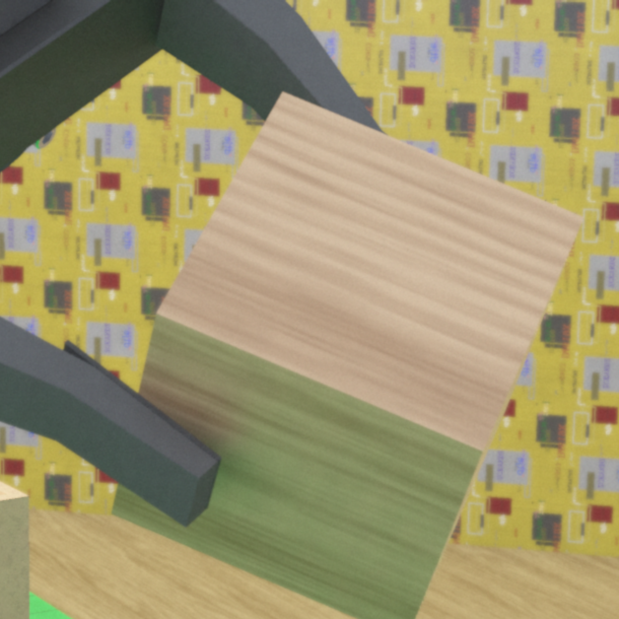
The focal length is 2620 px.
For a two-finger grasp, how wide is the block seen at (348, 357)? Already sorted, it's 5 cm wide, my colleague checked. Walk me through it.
Actual size ≈ 5.0 cm (as stated)
There's nothing to calculate: the width is 5.0 cm.
